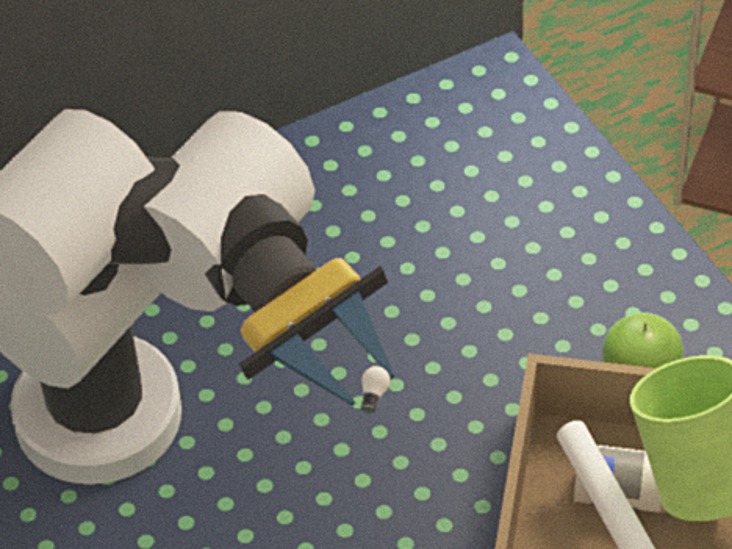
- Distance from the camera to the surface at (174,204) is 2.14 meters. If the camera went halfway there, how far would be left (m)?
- It works out to 1.07 meters.
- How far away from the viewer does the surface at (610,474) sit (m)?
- 2.25 meters.
